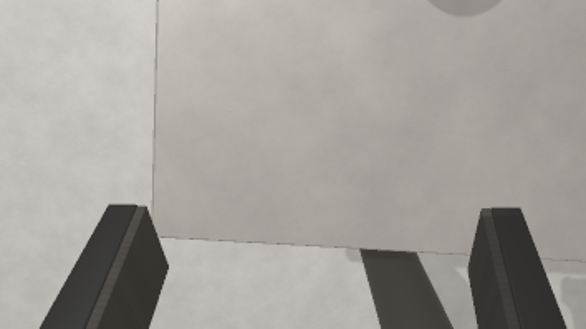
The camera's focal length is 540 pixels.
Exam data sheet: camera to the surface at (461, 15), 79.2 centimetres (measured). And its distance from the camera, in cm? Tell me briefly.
79.2 centimetres.

